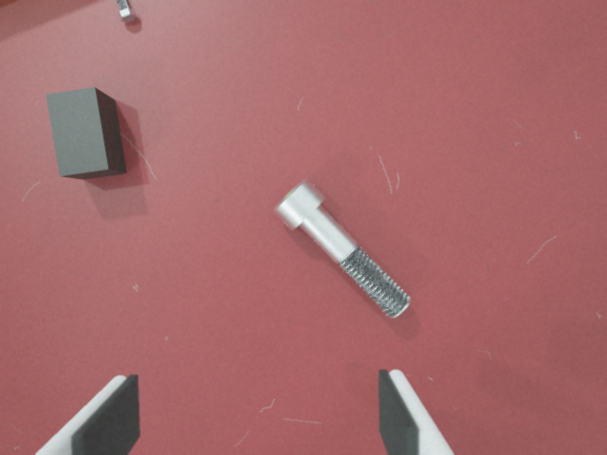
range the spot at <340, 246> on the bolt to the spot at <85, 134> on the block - 14 centimetres.
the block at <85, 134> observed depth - 22 centimetres.
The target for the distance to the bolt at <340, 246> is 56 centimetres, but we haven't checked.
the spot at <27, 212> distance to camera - 25 centimetres.
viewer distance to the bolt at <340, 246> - 23 centimetres.
